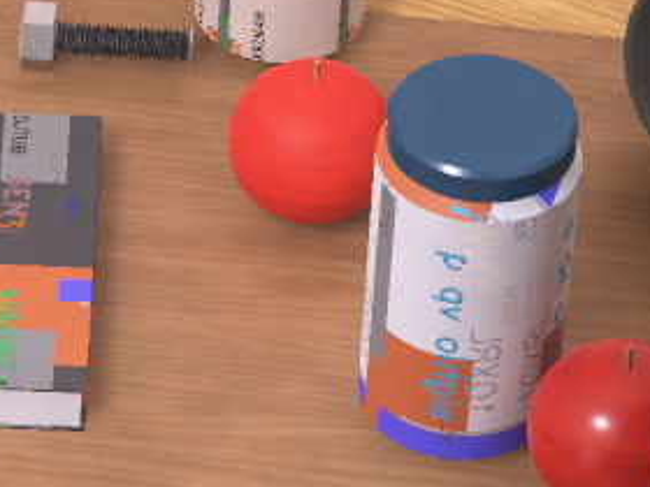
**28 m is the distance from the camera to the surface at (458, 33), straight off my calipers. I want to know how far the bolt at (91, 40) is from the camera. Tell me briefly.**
The bolt at (91, 40) sits about 2.01 m away.

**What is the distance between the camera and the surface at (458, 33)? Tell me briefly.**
Roughly 2.06 m. The 28 m figure must have the wrong number or unit.

